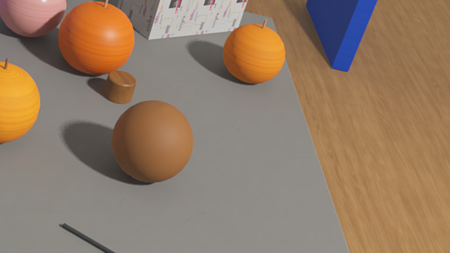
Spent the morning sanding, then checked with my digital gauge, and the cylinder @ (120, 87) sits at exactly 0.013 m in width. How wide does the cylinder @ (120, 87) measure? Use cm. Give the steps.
True size ≈ 1.3 cm, as given
There's nothing to calculate: the width is 1.3 cm.
